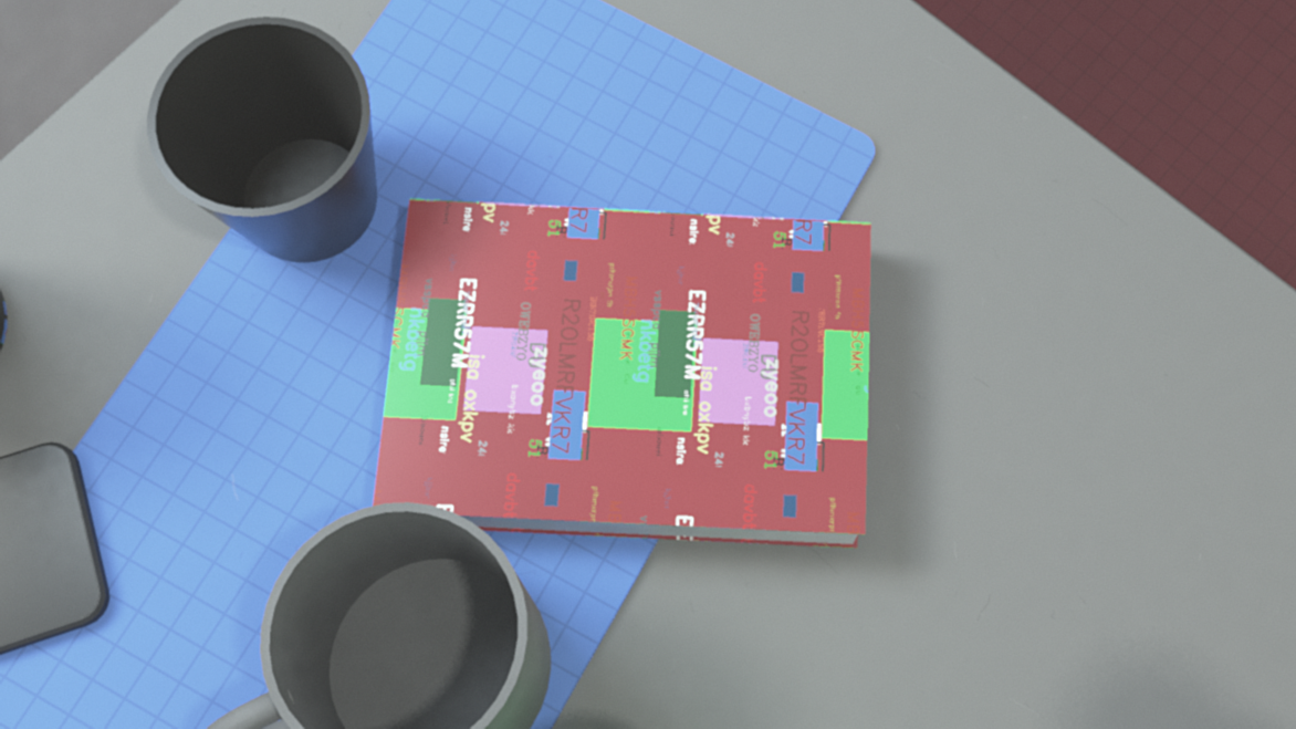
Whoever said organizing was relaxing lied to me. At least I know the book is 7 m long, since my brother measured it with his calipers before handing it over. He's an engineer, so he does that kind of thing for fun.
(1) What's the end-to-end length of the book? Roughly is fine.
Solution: About 7 inches, going by the photo. Is 7 m a typo?
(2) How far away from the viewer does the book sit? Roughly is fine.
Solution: 25 inches
